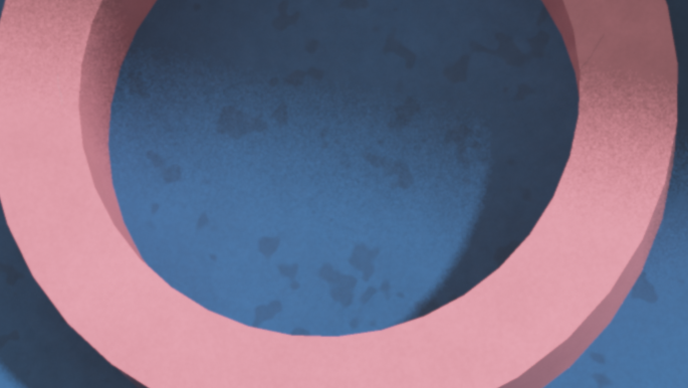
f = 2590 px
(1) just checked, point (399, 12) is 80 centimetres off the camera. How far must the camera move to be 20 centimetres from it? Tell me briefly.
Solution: Going by the figure you gave, it's 60 centimetres.
